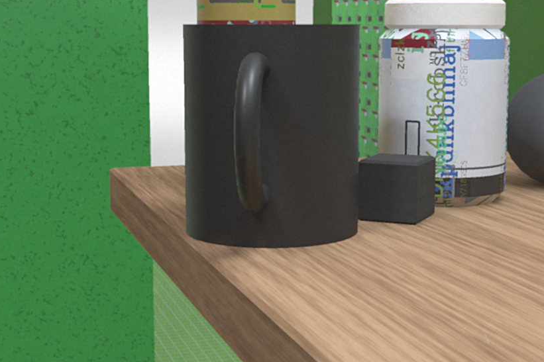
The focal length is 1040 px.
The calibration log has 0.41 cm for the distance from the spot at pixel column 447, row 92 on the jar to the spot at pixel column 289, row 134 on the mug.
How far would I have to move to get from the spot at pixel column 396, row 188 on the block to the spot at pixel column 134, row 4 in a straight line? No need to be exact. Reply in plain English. About 159 cm.
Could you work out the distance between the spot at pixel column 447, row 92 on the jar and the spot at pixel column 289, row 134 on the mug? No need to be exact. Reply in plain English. It looks closer to 12 cm, so I'd double-check that 0.41 cm.
